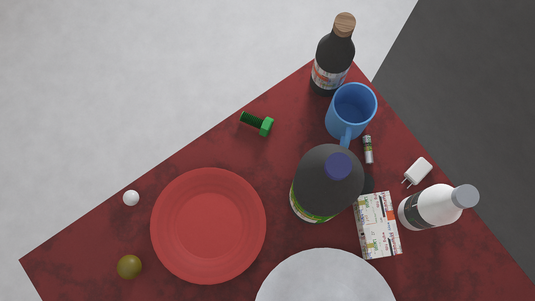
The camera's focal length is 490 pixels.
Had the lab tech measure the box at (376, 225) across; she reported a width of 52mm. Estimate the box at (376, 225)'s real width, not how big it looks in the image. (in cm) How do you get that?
Actual size ≈ 5.2 cm, as given
There's nothing to calculate: the width is 5.2 cm.
